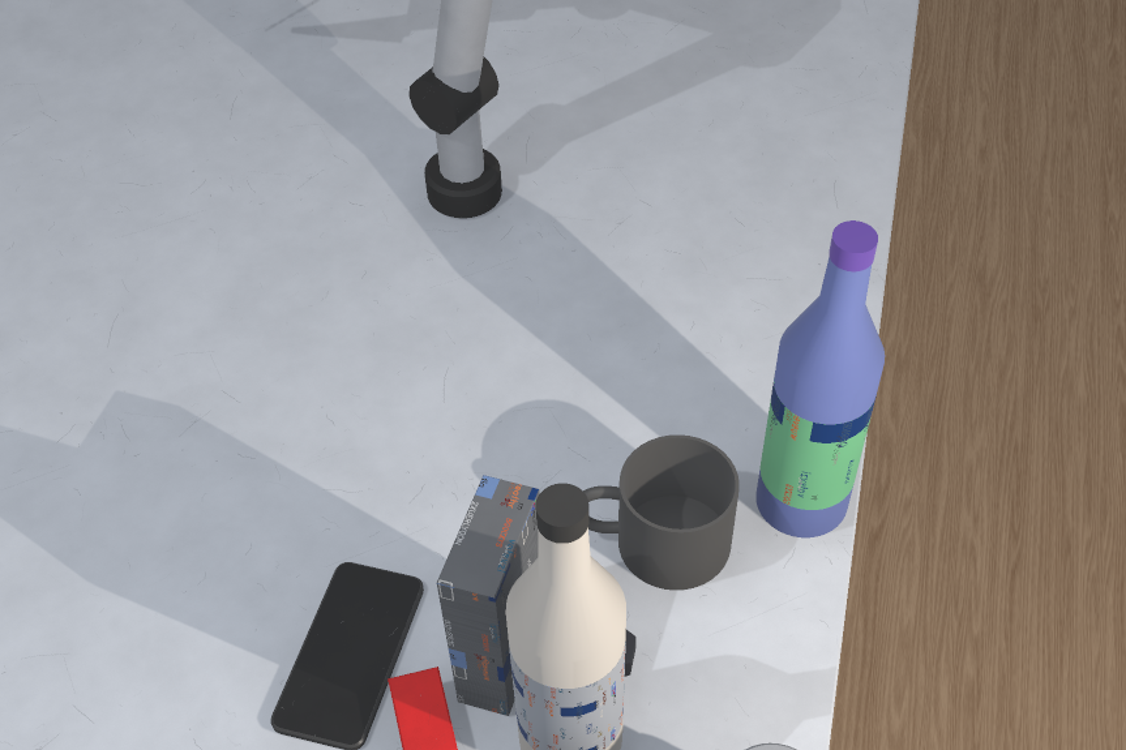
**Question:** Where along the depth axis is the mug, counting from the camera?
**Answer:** The camera is 1163mm from the mug.

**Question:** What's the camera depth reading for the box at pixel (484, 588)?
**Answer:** Its depth is about 916mm.

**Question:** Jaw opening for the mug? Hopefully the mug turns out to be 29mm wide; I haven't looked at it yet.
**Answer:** Probably around 114mm.

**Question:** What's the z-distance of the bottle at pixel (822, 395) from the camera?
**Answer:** I'd estimate 1001mm.

